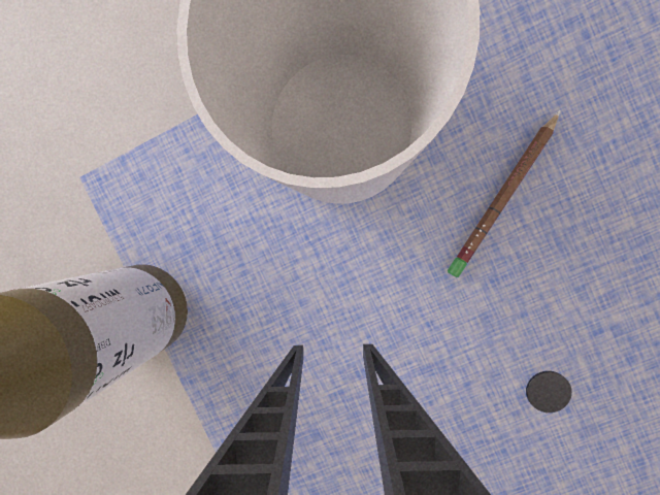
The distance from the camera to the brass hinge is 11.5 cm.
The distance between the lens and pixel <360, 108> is 19.1 cm.
